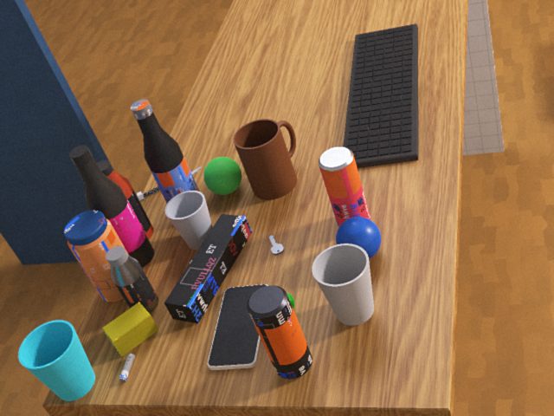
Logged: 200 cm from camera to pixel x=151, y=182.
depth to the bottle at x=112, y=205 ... 164 cm
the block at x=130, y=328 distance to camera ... 155 cm
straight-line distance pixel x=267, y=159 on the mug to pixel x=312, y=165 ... 17 cm
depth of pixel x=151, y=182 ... 200 cm
